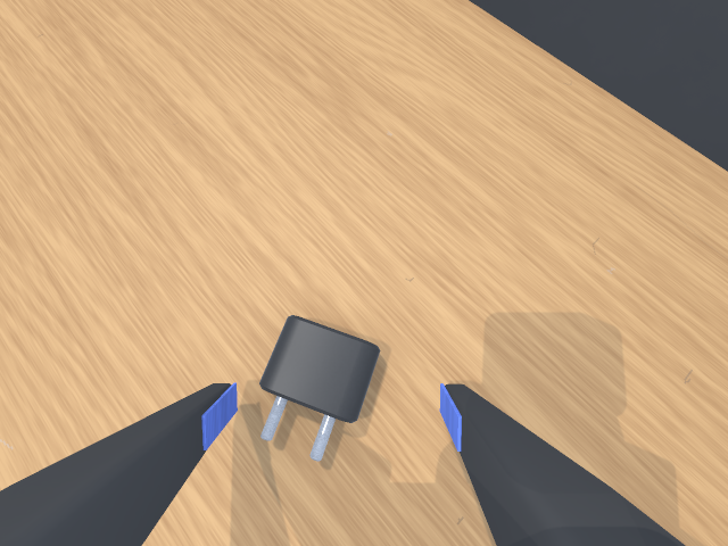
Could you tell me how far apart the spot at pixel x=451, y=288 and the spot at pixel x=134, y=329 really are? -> Roughly 13.6 centimetres in a straight line.
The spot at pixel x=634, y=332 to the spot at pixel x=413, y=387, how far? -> Just about 9.5 centimetres.
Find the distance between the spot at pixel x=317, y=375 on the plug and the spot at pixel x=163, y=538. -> Close to 7.9 centimetres.
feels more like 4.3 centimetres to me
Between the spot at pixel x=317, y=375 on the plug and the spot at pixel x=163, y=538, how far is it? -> About 7.9 centimetres apart.
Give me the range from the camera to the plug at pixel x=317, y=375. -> Its depth is about 11.4 centimetres.
